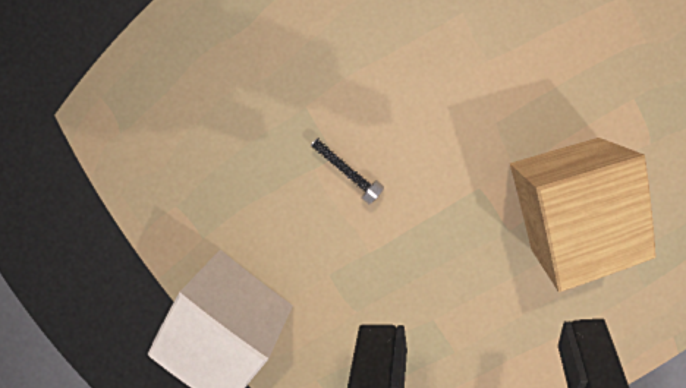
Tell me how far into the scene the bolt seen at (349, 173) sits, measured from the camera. 192 mm.
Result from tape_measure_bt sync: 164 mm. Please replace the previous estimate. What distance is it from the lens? 164 mm.
